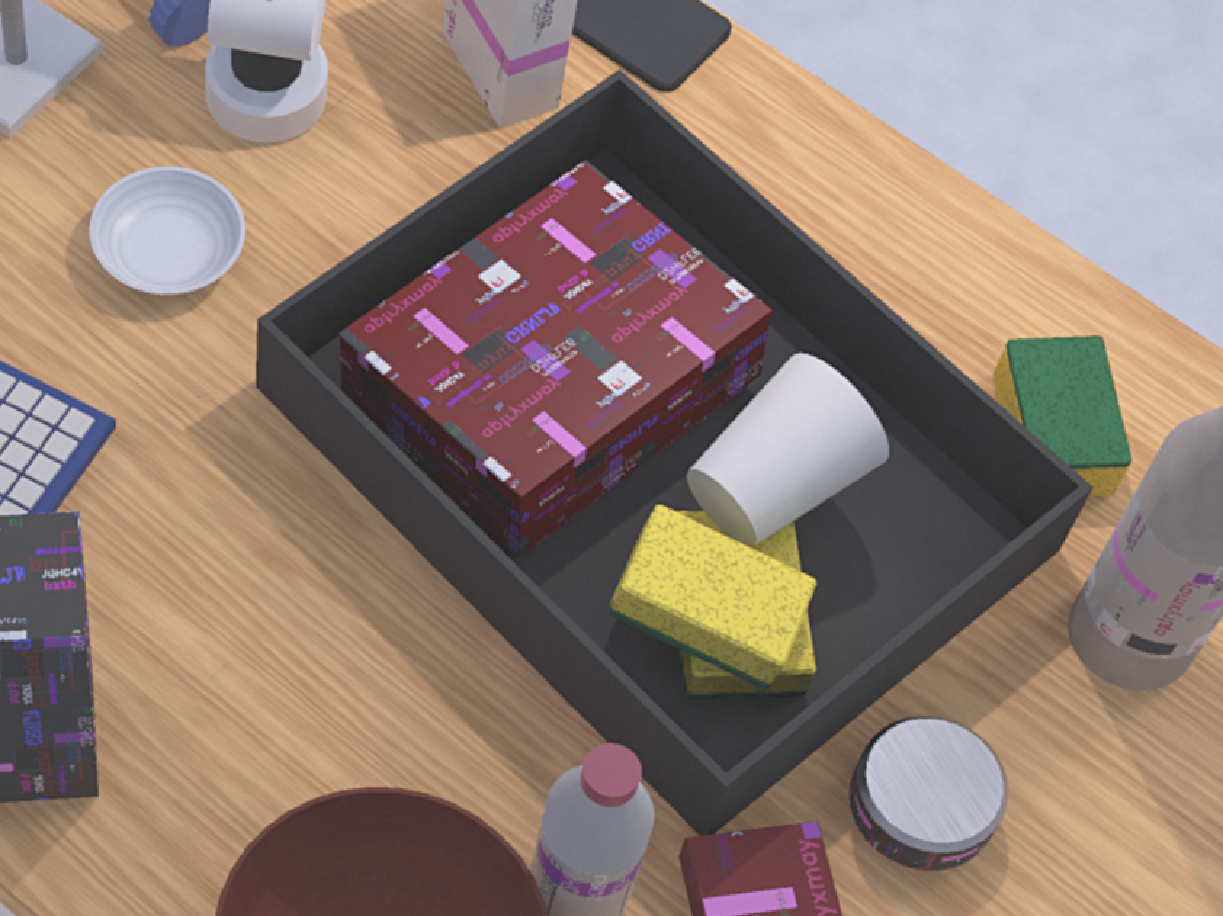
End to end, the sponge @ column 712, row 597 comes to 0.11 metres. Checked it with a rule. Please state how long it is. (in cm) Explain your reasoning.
Real span ≈ 11.0 cm, as given
So the length is 11.0 cm.
